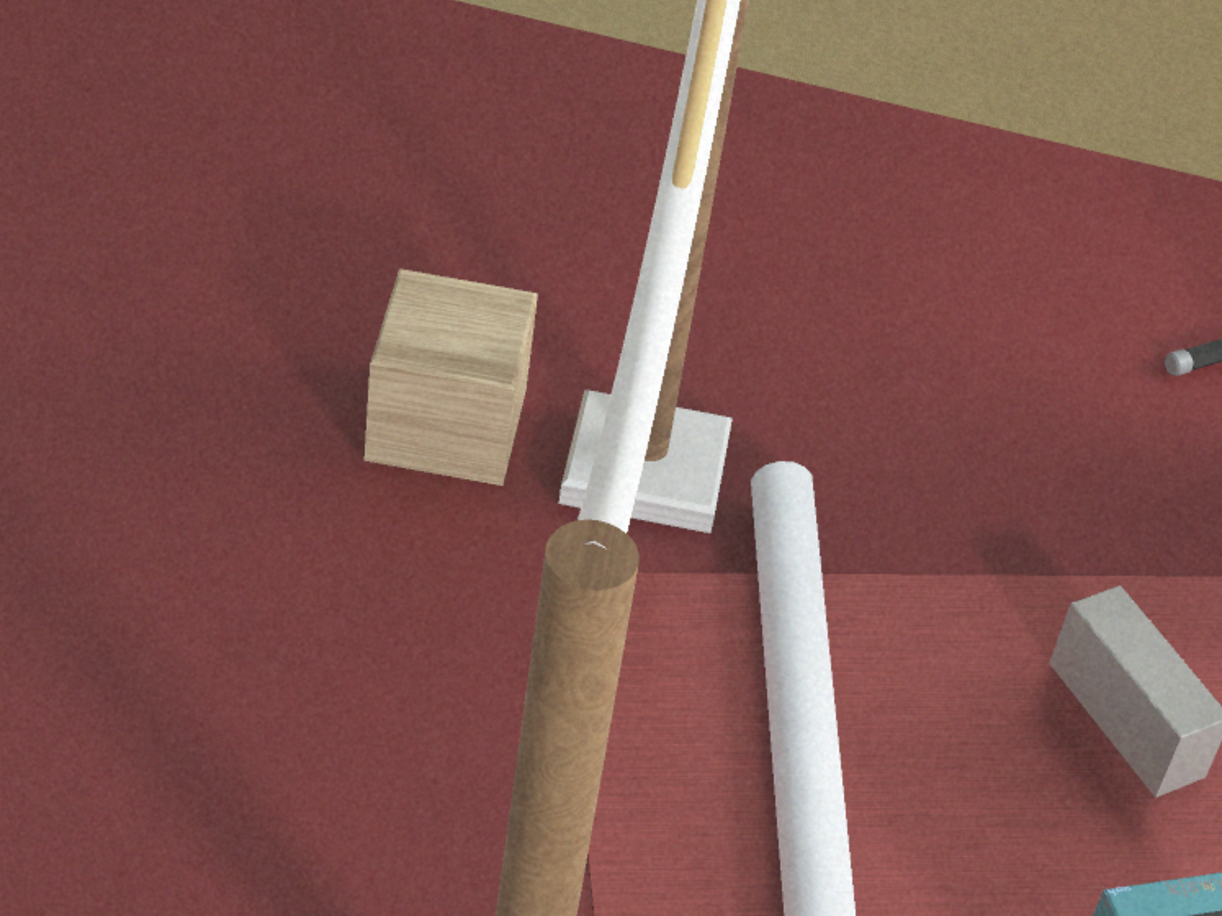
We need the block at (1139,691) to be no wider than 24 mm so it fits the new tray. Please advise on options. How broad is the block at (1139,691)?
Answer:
41 mm
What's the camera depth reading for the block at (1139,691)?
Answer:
955 mm
